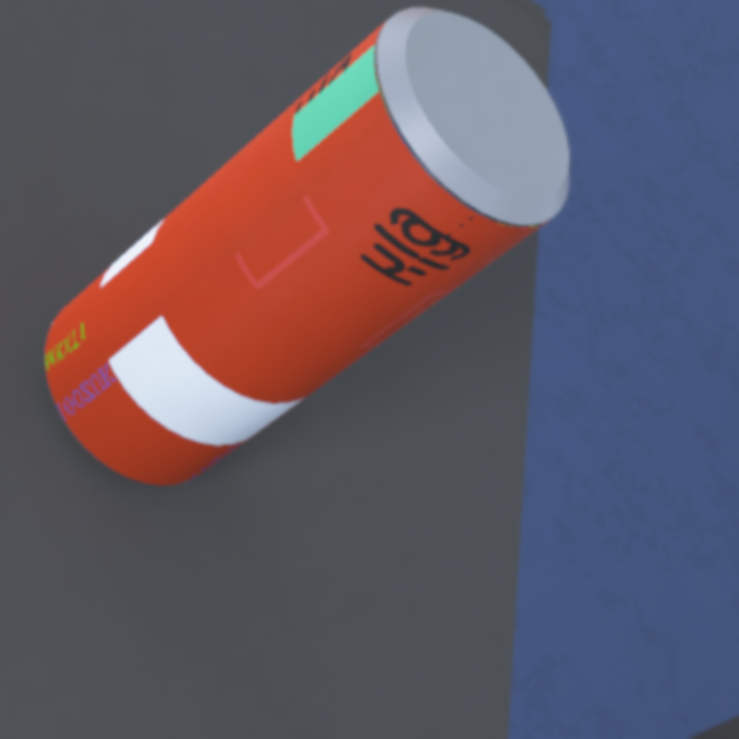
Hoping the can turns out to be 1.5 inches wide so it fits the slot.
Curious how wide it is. Around 2 inches
